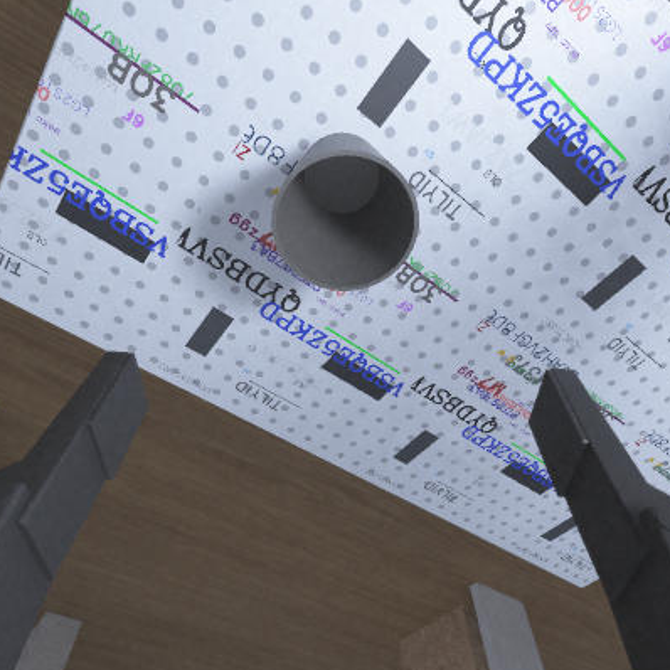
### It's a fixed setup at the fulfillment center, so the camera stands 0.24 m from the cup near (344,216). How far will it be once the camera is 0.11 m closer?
0.13 m.

